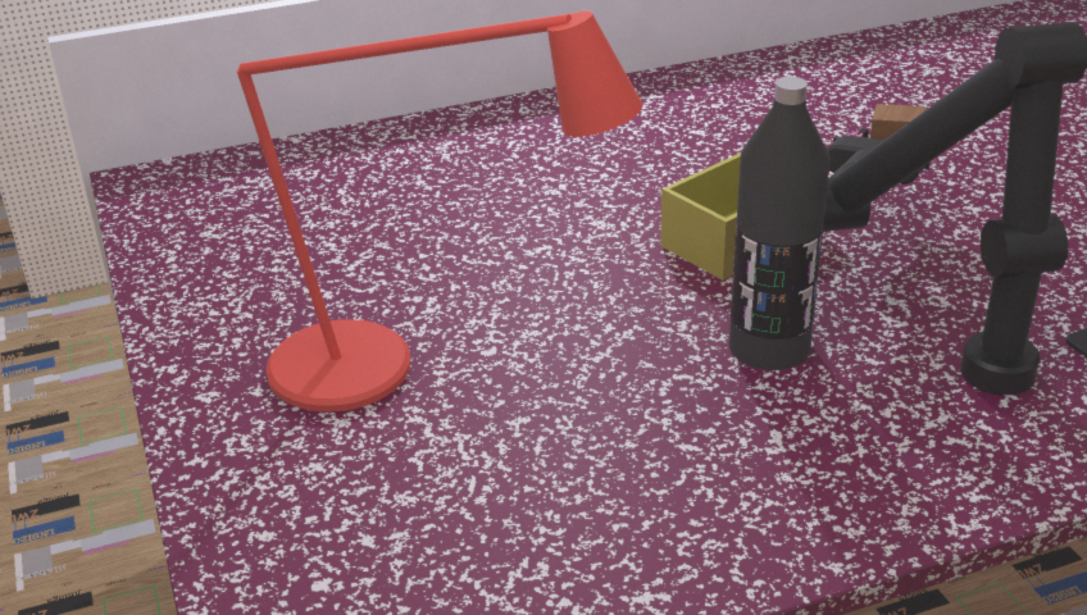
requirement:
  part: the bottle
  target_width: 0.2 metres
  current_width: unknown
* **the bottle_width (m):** 0.08
